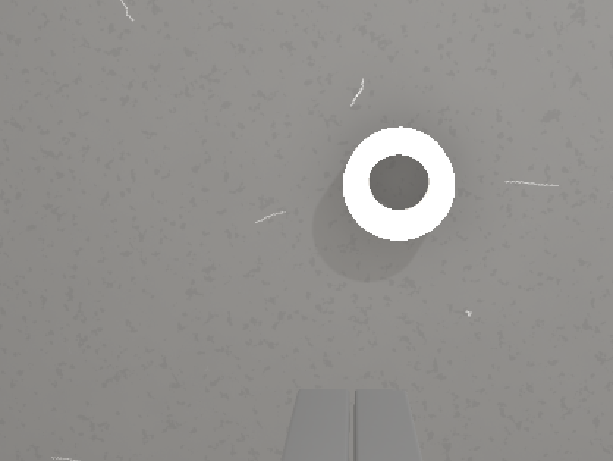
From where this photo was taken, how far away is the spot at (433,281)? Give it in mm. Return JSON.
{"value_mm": 389}
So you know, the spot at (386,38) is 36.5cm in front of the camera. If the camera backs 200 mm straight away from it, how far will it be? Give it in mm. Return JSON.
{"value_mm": 565}
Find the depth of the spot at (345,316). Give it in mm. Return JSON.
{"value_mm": 399}
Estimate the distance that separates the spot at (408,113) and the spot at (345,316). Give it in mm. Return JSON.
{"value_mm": 116}
